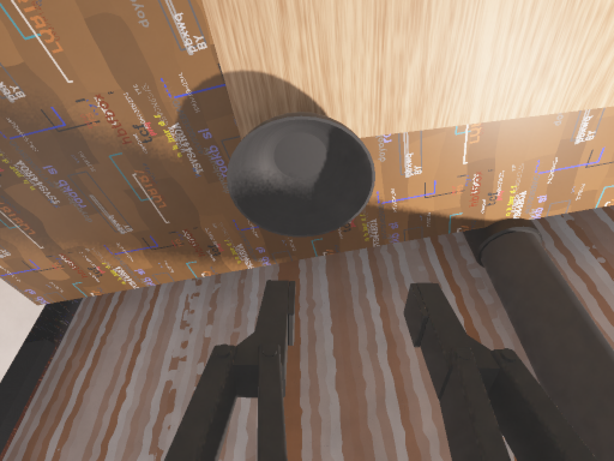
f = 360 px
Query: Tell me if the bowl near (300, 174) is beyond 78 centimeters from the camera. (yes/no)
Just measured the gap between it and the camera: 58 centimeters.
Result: no
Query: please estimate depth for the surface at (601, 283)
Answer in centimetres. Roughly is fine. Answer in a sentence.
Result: The depth of the surface at (601, 283) is 69 centimeters.
